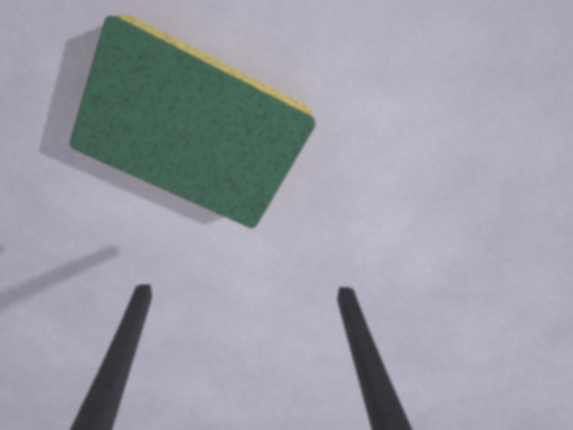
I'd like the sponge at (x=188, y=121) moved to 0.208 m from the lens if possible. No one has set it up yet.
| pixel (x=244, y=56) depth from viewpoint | 0.188 m |
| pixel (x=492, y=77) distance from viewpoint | 0.2 m |
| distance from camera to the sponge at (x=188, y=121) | 0.177 m |
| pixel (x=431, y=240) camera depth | 0.247 m |
